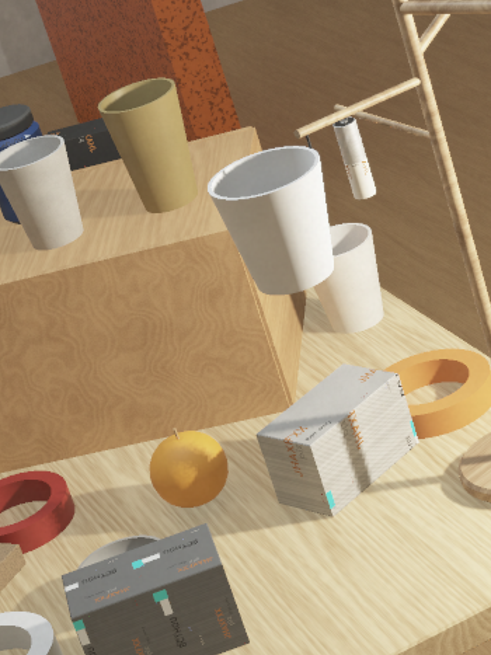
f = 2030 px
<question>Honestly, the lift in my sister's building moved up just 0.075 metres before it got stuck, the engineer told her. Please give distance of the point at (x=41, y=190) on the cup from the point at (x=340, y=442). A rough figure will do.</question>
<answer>0.4 metres</answer>
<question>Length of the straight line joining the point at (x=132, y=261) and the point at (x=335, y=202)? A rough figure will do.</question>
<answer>2 metres</answer>
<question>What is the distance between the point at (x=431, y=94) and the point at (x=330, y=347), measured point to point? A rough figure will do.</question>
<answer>0.5 metres</answer>
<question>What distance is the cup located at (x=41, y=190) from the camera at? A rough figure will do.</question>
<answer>1.8 metres</answer>
